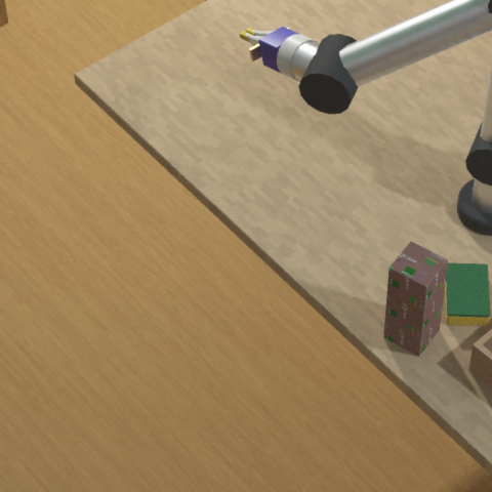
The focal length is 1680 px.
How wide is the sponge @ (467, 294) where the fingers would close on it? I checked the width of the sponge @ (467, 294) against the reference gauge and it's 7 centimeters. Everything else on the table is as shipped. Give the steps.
Actual span = 7.0 cm (from the question)
So the width is 7.0 cm.
